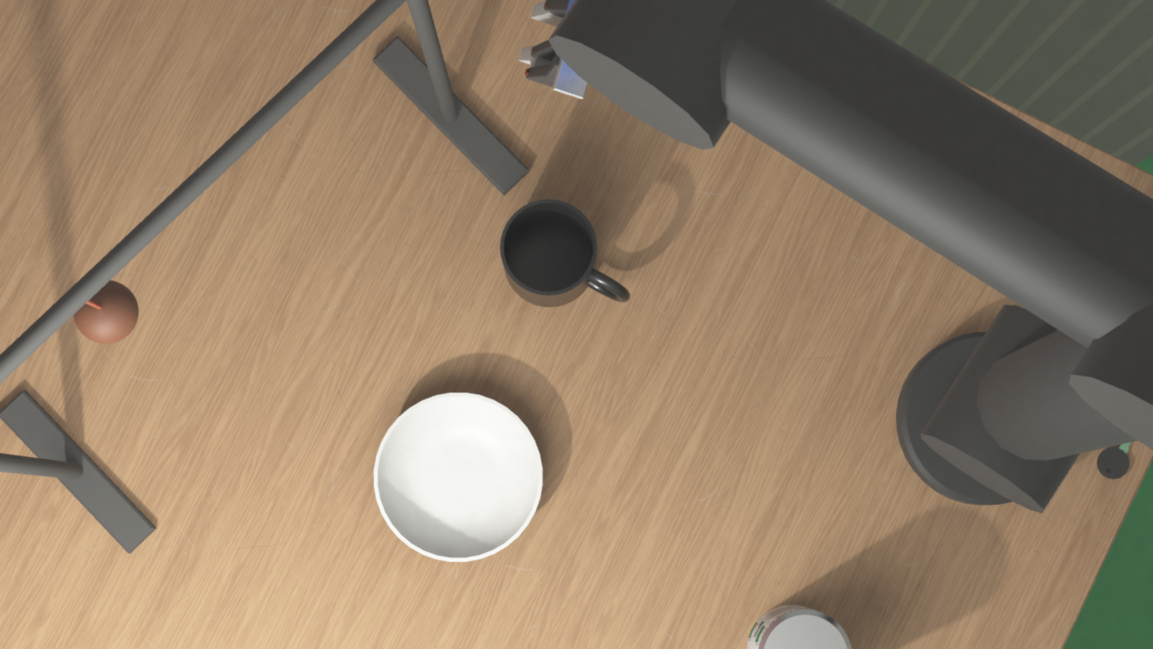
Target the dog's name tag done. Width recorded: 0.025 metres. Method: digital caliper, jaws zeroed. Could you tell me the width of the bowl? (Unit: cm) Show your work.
Distance from the camera ≈ 175.4 cm
Endpoints: (374, 477), (542, 477)
Size in pixels = 542 - 374 = 168 px
Focal length ≈ 2140 px
Actual size = distance from the camera · size in pixels / focal length = 175.4 · 168 / 2140 = 13.8 cm
